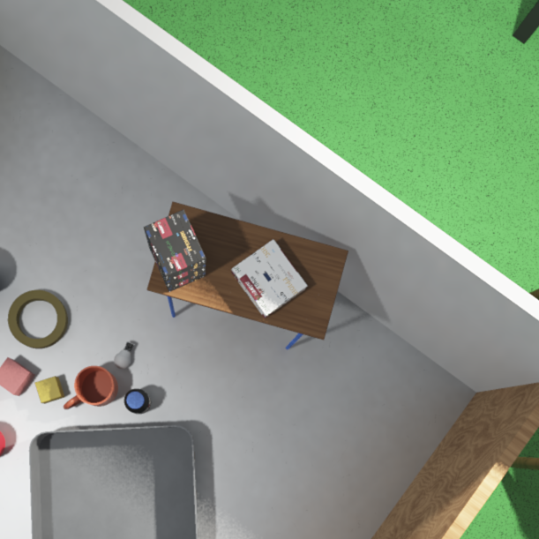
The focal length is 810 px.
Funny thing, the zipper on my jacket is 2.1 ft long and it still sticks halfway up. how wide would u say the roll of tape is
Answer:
Approximately 0.4 ft
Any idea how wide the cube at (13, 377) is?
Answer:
Approximately 0.2 ft
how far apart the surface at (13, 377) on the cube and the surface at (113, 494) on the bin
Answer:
Approximately 0.9 ft
